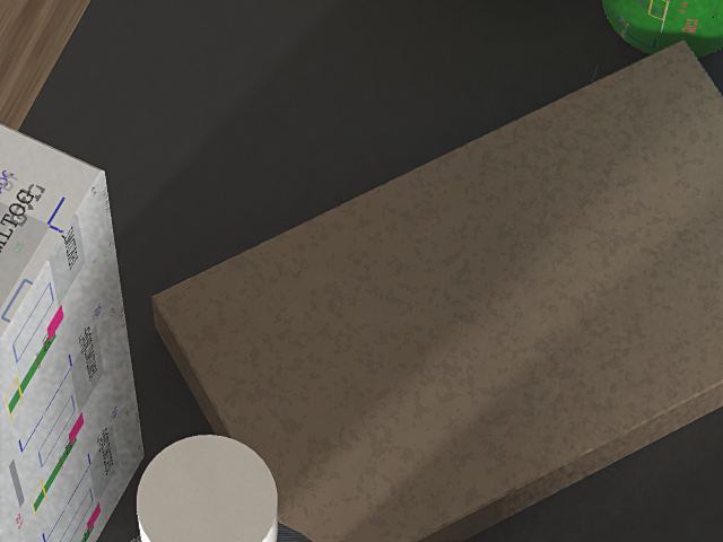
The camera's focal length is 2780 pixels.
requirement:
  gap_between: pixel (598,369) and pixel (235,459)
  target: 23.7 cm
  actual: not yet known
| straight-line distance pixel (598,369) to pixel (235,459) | 32.4 cm. |
